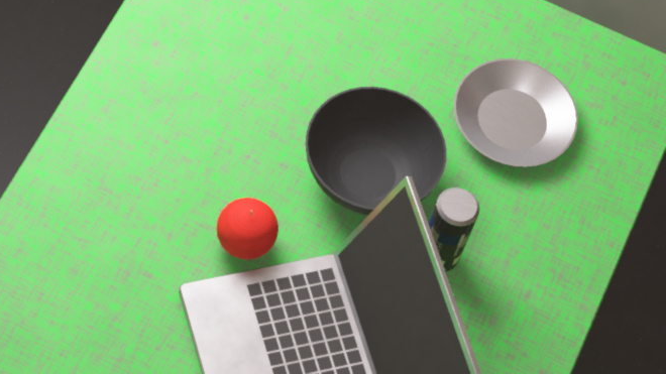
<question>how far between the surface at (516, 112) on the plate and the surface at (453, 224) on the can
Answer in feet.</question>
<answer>1 foot</answer>
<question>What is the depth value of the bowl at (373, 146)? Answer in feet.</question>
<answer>9.1 feet</answer>
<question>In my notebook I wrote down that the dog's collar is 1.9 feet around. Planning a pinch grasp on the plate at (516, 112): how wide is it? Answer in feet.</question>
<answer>0.5 feet</answer>
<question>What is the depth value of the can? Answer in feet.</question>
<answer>8.4 feet</answer>
